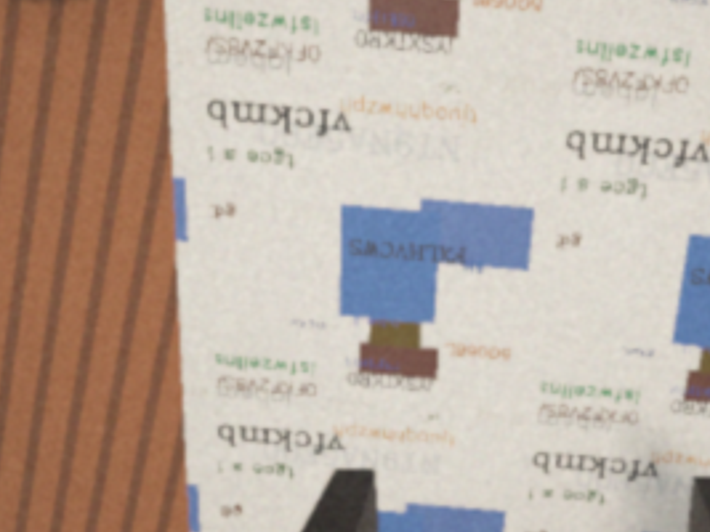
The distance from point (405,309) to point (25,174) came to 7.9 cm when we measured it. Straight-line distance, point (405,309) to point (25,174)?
7.9 cm
